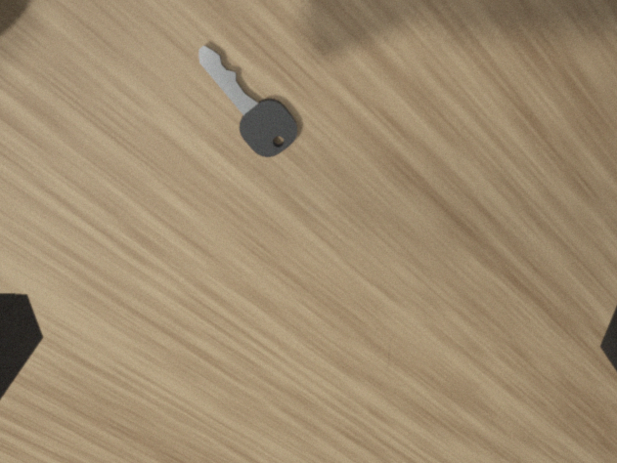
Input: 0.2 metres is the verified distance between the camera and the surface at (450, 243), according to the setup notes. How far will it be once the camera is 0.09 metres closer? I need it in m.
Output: 0.11 metres
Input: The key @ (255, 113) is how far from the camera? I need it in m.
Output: 0.169 metres
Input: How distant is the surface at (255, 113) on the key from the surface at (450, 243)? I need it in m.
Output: 0.093 metres
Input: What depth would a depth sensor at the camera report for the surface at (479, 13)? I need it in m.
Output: 0.159 metres
